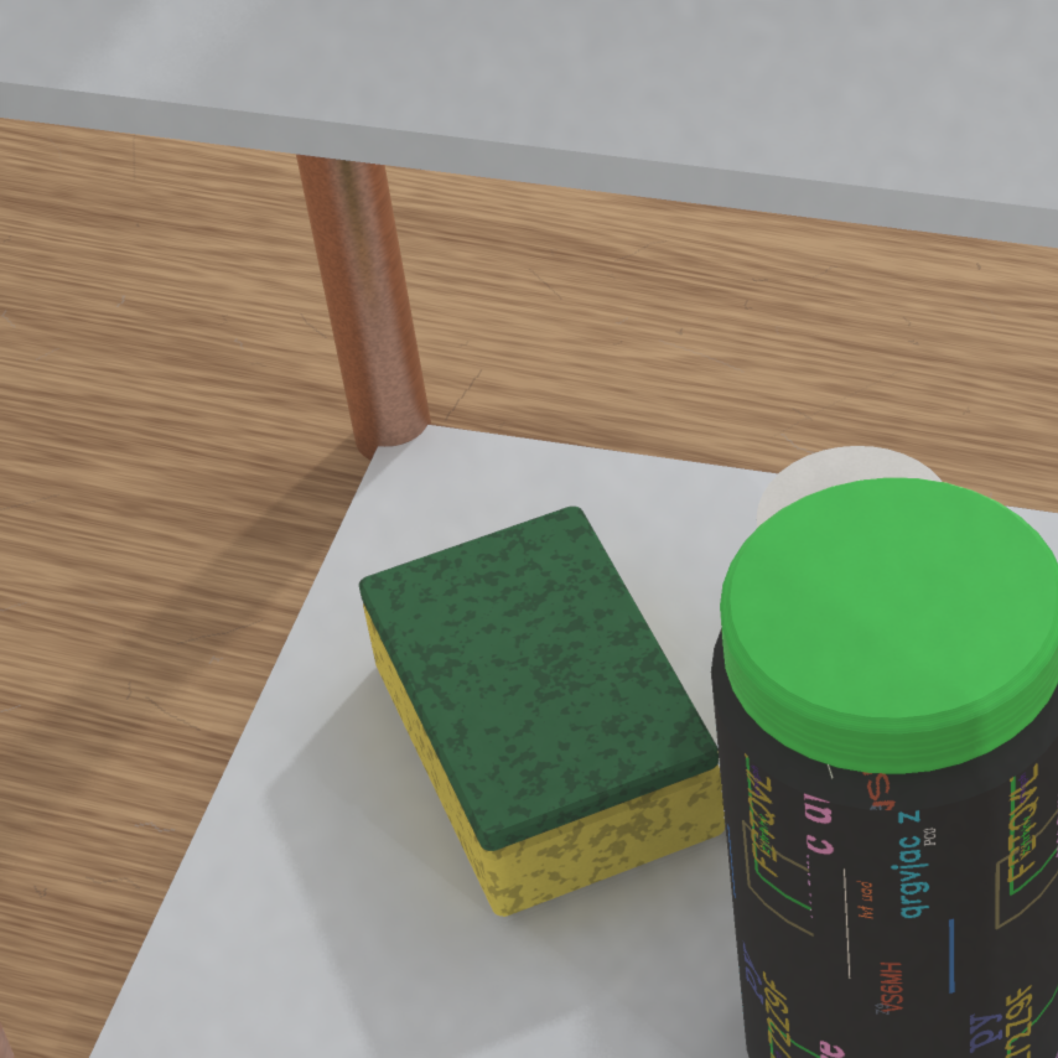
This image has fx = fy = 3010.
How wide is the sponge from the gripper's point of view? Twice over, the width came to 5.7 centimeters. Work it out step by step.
Real span ≈ 5.7 cm, as given
So the width is 5.7 cm.
